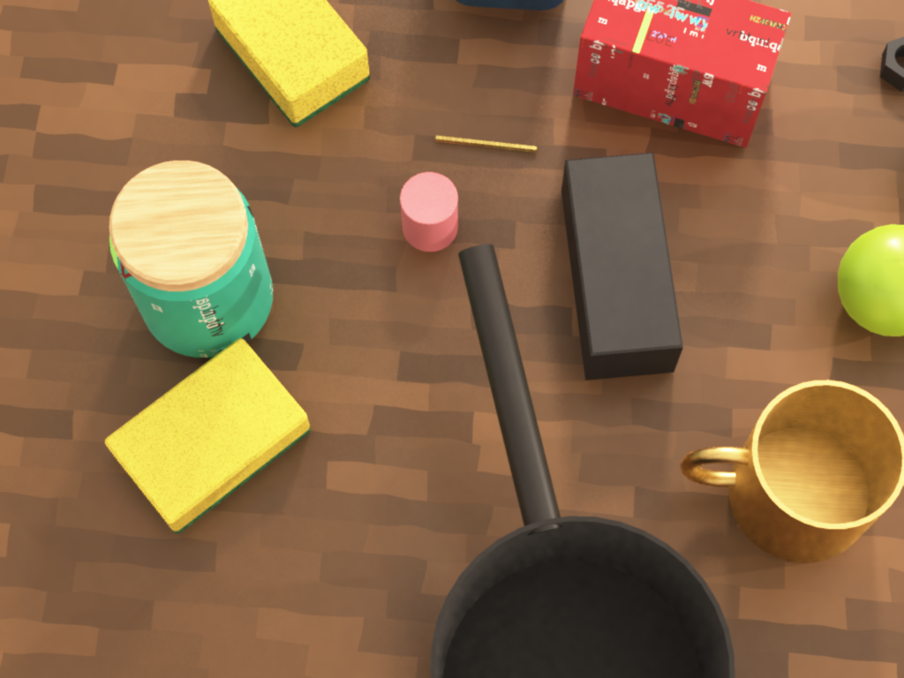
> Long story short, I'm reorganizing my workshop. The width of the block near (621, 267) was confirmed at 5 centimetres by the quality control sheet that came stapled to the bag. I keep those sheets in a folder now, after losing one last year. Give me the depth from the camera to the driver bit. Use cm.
About 88 centimetres.
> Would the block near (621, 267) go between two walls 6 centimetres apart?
Yep.
